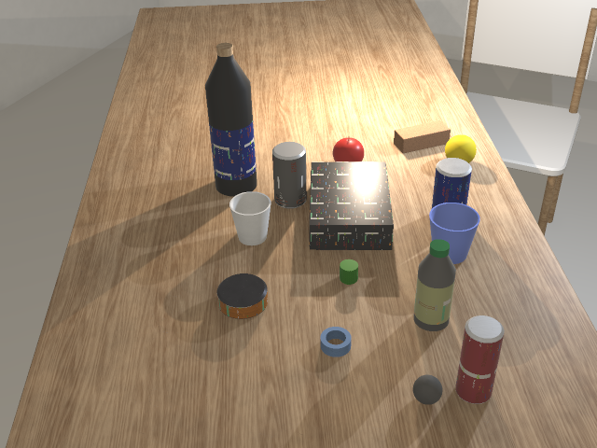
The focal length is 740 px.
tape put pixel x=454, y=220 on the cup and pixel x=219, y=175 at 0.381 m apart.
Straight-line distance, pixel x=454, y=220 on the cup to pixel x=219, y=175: 0.381 m.
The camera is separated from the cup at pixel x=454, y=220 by 1.072 m.
